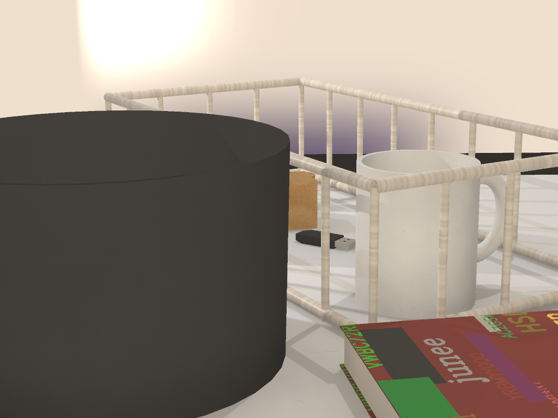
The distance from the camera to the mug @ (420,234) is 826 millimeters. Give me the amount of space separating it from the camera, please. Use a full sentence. The camera sees the mug @ (420,234) at a depth of 826 millimeters.
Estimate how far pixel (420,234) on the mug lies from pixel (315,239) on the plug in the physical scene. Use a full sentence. A straight line from pixel (315,239) on the plug to pixel (420,234) on the mug would be 230 millimeters long.
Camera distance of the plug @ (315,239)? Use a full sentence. The camera is separated from the plug @ (315,239) by 1043 millimeters.
